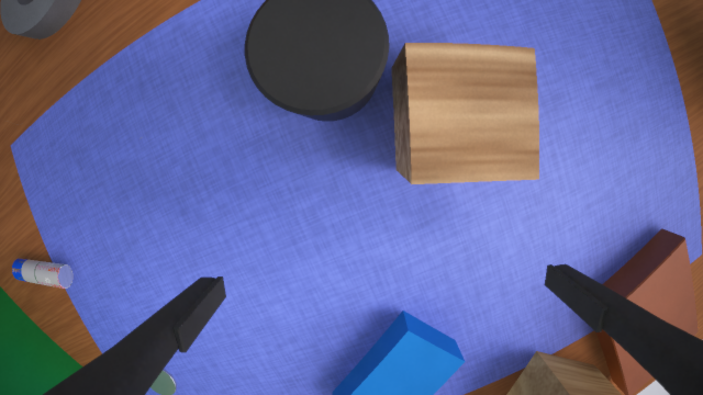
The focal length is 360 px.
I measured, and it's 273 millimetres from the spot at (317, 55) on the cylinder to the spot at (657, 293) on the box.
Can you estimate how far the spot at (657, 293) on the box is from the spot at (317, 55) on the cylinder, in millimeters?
273 millimetres
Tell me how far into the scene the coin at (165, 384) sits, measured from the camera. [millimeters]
236 millimetres
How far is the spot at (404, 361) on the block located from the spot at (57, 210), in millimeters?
275 millimetres
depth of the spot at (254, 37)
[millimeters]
128 millimetres
